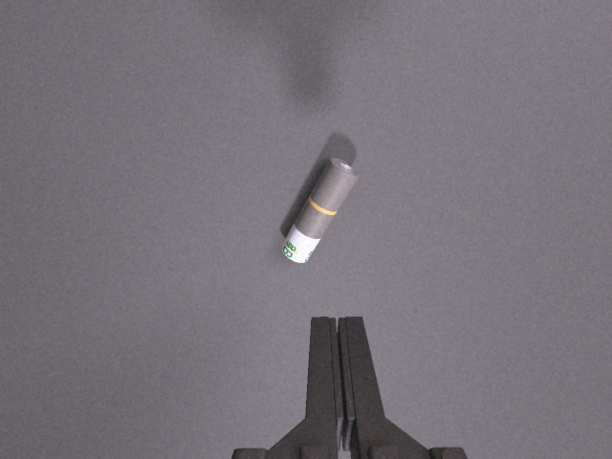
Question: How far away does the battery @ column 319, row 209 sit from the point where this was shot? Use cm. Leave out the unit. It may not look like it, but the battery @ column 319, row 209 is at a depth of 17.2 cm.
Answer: 17.2

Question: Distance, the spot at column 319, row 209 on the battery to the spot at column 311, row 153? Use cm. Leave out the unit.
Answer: 2.5

